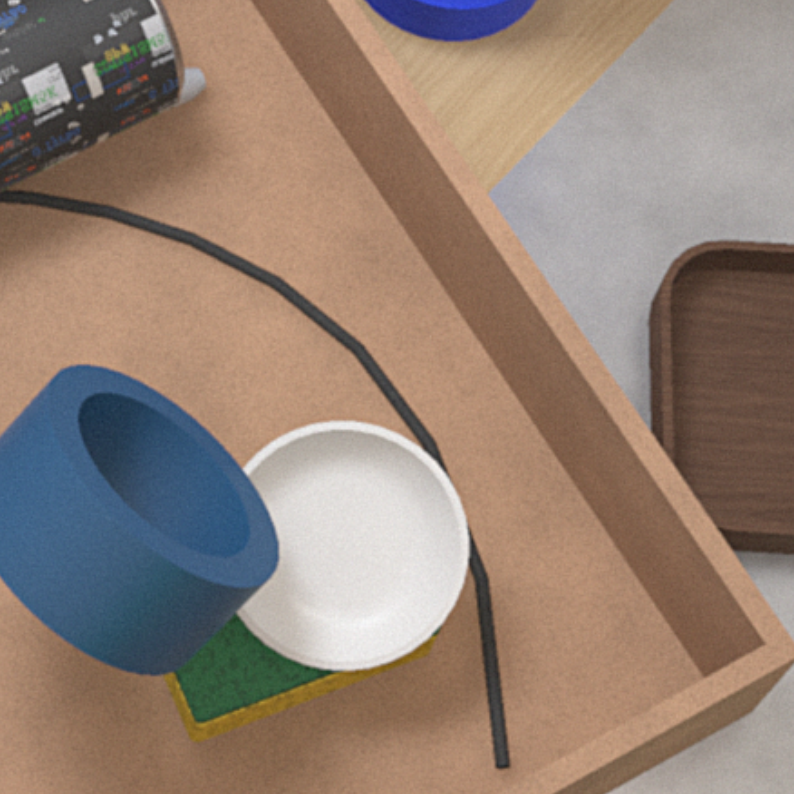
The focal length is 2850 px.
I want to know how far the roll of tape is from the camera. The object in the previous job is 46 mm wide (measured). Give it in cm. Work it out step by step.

Physical size: about 9.9 cm
Opposite edges: (17, 419), (222, 624)
Size in the image = sqrt((222 - 17)^2 + (624 - 419)^2) = 290 px
Distance = focal length * physical size / size in the image = 2850 * 9.9 / 290 = 97.3 cm
